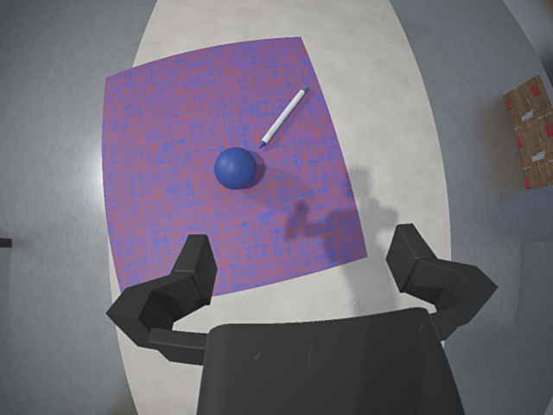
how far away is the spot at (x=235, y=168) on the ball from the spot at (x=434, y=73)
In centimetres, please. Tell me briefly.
158.8 cm or so.
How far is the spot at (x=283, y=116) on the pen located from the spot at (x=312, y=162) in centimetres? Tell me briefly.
roughly 8.2 cm
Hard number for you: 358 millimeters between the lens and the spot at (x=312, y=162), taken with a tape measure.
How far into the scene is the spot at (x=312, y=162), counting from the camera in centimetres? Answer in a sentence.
I'll go with the given 35.8 cm.
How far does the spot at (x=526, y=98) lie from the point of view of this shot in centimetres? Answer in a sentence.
The depth is 103.2 cm.
